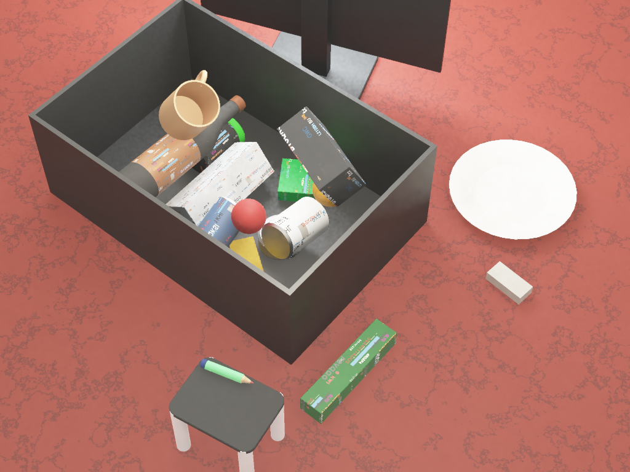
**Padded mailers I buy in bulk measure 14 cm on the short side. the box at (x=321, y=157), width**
7 cm.

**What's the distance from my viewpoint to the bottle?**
210 cm.

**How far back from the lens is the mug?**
212 cm.

